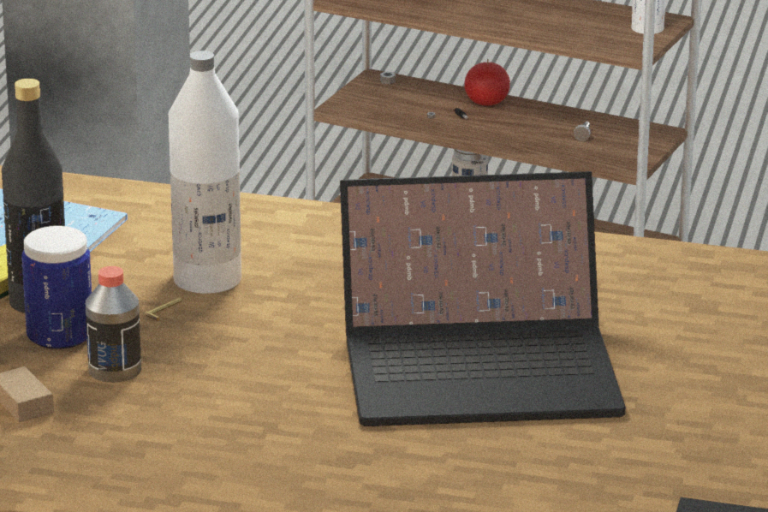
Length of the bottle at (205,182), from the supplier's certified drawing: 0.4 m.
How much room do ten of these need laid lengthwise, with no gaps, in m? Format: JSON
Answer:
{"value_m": 4}
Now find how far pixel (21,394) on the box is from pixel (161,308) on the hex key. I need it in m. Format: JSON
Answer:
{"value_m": 0.4}
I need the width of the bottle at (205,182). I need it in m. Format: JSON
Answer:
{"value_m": 0.1}
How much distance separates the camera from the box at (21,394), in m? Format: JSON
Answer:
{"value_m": 4.2}
